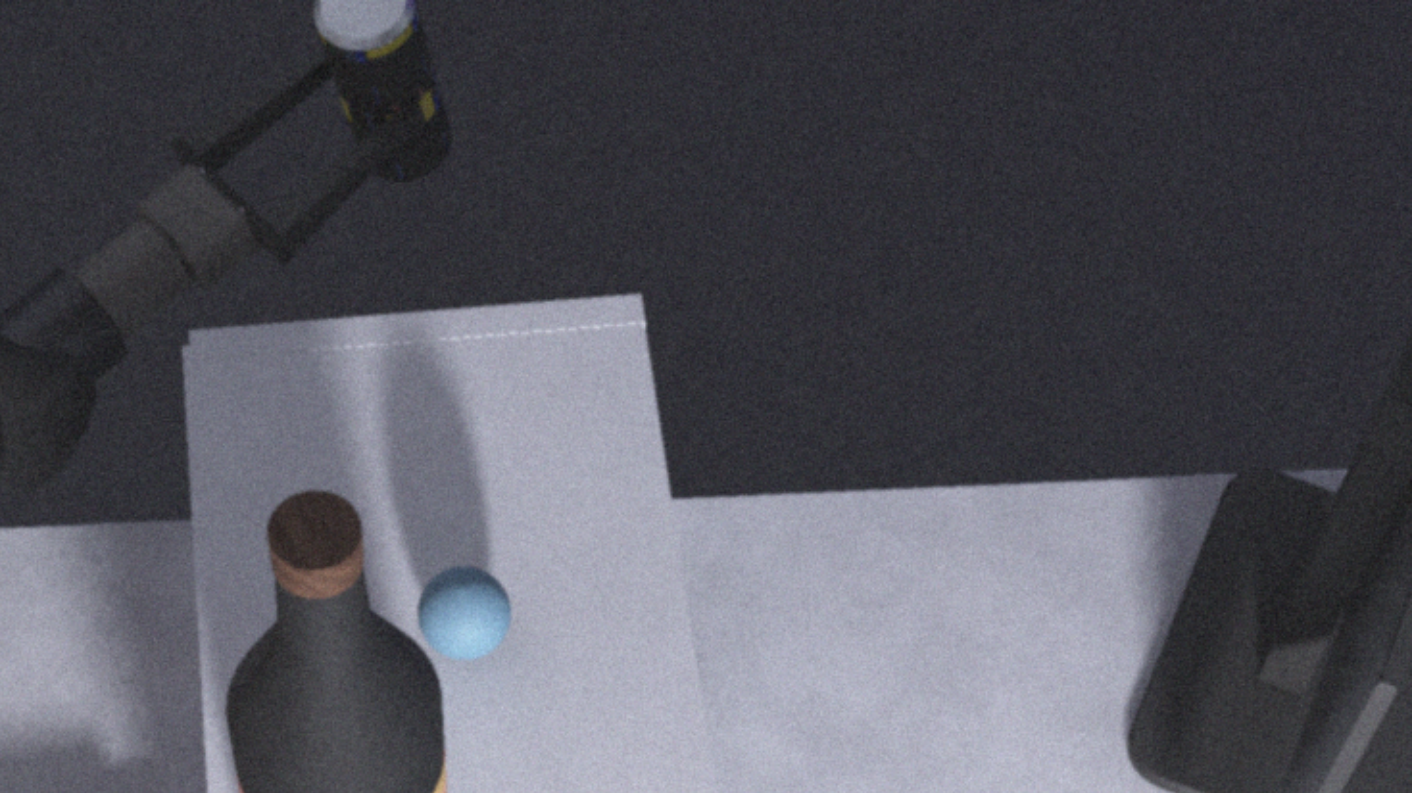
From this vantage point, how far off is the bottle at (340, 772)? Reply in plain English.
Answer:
That's 97.7 cm.
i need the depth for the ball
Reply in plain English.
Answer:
The depth is 119.3 cm.
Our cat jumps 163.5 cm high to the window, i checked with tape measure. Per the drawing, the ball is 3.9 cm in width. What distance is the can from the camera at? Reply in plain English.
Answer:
150.8 cm from the camera.
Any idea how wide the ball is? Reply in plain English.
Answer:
3.9 cm wide.
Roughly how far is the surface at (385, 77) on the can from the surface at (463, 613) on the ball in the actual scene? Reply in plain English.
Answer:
It comes to 42.4 cm.
